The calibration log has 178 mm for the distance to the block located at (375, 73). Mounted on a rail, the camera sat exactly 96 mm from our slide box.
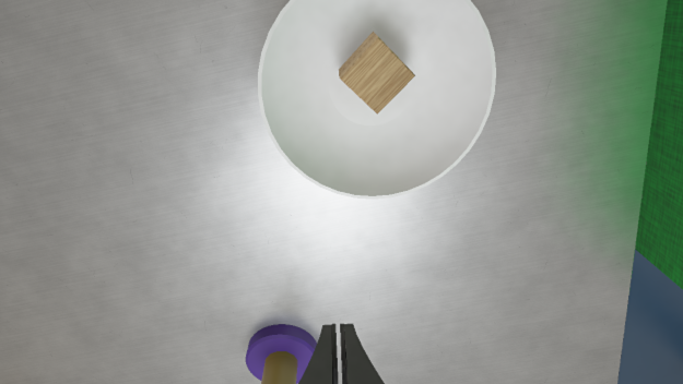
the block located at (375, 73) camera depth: 178 mm.
